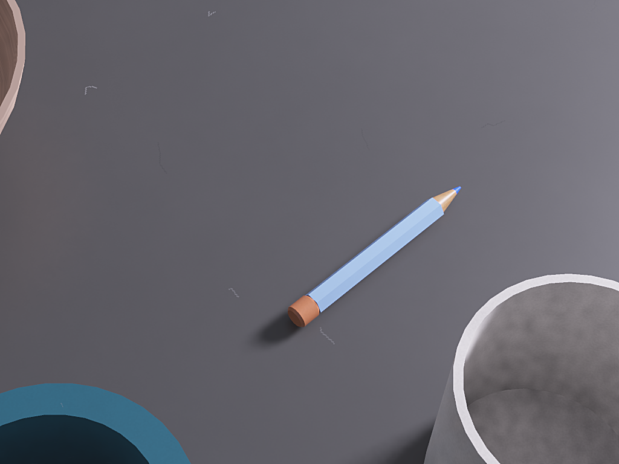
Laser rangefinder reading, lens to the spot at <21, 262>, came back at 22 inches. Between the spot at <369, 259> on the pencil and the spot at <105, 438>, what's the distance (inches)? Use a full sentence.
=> The vector from the spot at <369, 259> on the pencil to the spot at <105, 438> has a length of 6.8 inches.
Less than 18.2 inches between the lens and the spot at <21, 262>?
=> No
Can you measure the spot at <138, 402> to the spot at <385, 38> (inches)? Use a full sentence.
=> The straight-line distance between the spot at <138, 402> and the spot at <385, 38> is 11.2 inches.
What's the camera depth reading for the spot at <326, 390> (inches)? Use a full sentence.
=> Along the camera's viewing axis, the spot at <326, 390> is 20.5 inches out.
